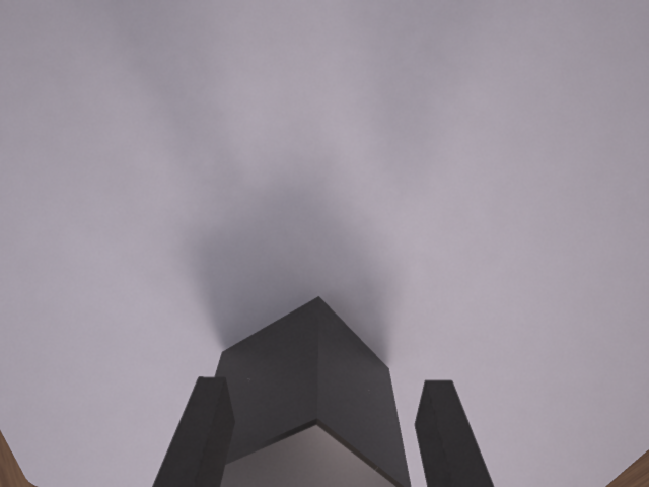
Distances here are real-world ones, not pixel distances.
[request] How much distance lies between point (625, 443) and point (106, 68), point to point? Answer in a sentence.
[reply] The direct distance between point (625, 443) and point (106, 68) works out to 11.4 inches.
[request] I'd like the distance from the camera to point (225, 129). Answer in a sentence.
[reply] The camera depth at point (225, 129) is 4.2 inches.
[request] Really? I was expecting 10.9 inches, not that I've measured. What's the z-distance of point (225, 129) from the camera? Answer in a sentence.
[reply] Seen from the camera, point (225, 129) lies at a depth of 4.2 inches.
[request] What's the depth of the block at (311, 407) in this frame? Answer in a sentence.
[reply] The block at (311, 407) has a depth from the camera of 4 inches.
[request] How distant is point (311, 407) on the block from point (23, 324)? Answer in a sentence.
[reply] Between point (311, 407) on the block and point (23, 324), the distance is 5.1 inches.
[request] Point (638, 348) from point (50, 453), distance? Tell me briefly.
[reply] Straight-line distance, point (638, 348) to point (50, 453): 11.8 inches.
